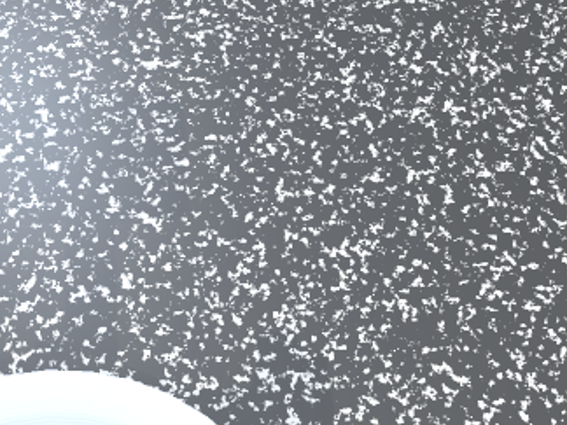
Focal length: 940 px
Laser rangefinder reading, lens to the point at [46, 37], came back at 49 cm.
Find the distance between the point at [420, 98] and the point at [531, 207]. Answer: 8 cm
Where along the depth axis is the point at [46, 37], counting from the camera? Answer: 49 cm
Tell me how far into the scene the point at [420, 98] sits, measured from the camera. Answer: 49 cm
